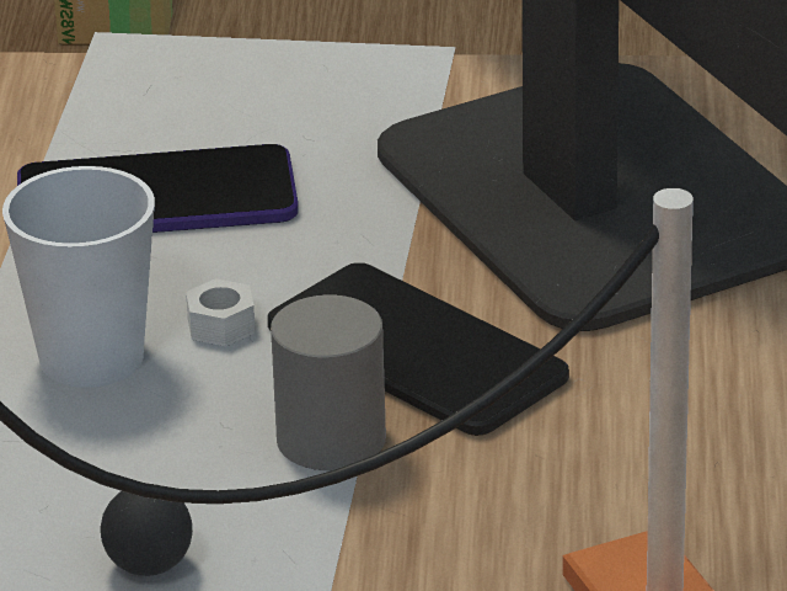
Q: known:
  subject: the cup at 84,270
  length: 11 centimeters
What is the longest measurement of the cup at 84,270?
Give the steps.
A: Physical size ≈ 11.0 cm (your figure)
There's nothing to calculate: the length is 11.0 cm.
